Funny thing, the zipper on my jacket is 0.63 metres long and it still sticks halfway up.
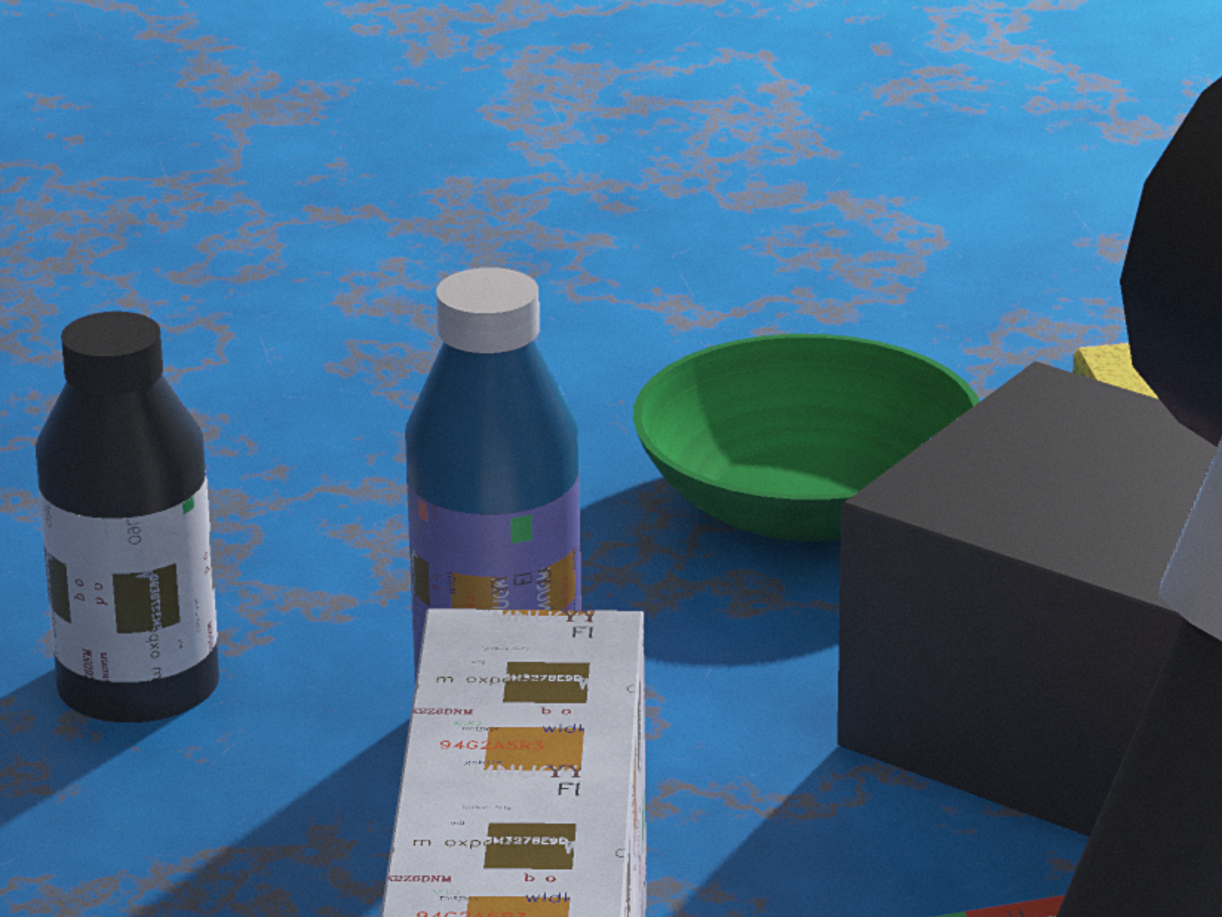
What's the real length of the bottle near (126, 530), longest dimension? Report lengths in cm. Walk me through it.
Depth ≈ 132.6 cm
Edges: (109, 311), (140, 721)
Size in pixels = √((140 - 109)² + (721 - 311)²) = 411 px
Focal length ≈ 4310 px
True size = depth · size in pixels / focal length = 132.6 · 411 / 4310 = 12.6 cm
